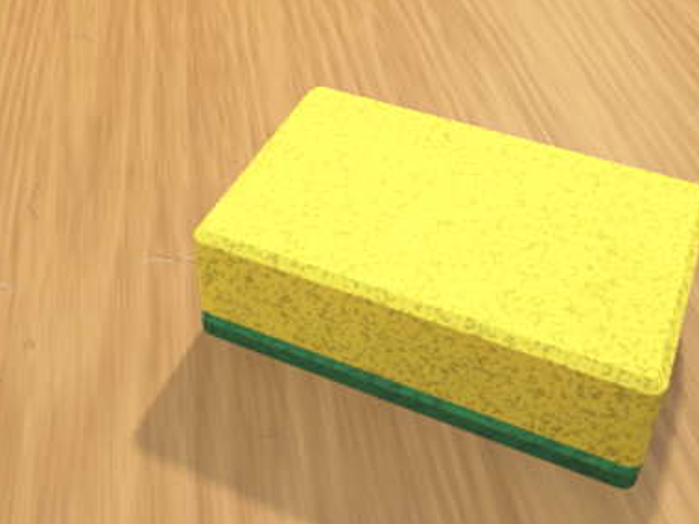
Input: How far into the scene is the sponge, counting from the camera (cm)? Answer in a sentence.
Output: The sponge sits about 19.2 centimeters away.
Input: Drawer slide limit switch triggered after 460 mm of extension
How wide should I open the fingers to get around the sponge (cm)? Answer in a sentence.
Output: I'd say 6.5 centimeters.
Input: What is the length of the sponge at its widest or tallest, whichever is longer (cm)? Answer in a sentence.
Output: My estimate is 9.2 centimeters.
